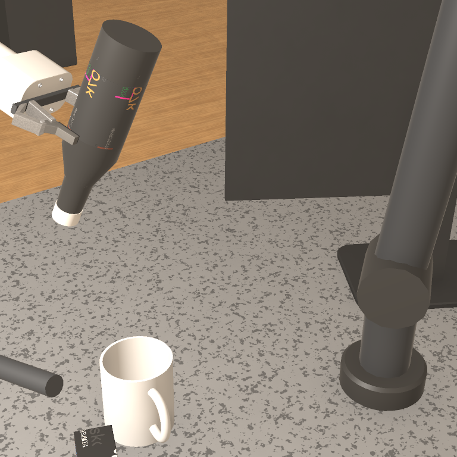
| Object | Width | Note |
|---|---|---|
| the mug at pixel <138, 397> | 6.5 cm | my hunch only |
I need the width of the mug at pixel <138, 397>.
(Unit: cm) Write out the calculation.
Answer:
Distance ≈ 86.9 cm
Edges: (102, 394), (173, 388)
Size in the image = √((173 − 102)² + (394 − 388)²) = 71 px
Focal length ≈ 810 px
Physical size = distance × size in the image ÷ focal length = 86.9 × 71 ÷ 810 = 7.6 cm
